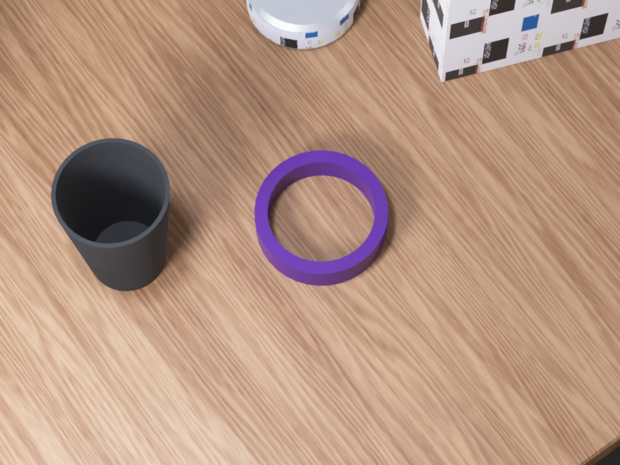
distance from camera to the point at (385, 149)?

Approx. 4.8 feet.

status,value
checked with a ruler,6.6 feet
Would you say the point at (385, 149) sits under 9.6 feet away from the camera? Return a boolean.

True

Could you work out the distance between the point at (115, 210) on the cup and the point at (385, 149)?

Approx. 0.9 feet.

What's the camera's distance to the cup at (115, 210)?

Approx. 6.4 feet.

